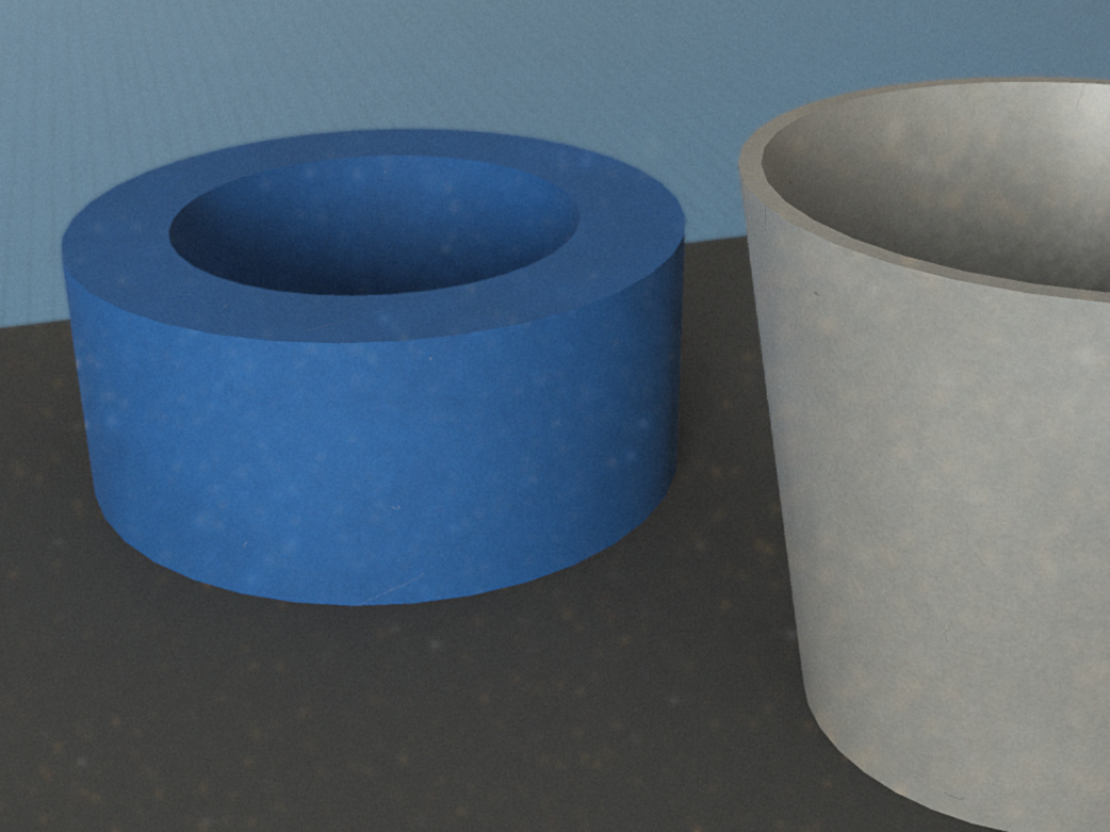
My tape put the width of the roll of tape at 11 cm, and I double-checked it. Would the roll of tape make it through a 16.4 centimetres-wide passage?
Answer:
Yep
